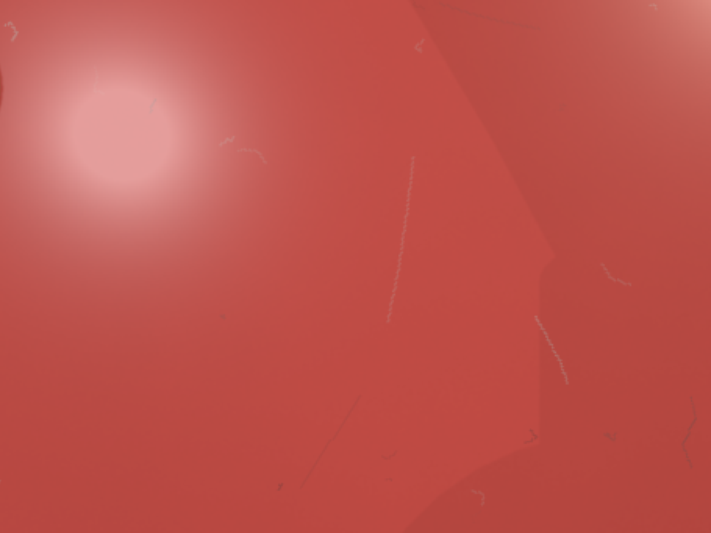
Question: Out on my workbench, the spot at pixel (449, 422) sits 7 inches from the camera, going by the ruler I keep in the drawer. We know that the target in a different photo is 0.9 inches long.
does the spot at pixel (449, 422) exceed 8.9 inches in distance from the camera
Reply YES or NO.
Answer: NO

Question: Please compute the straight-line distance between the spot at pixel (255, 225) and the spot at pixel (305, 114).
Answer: It comes to 0.9 inches.

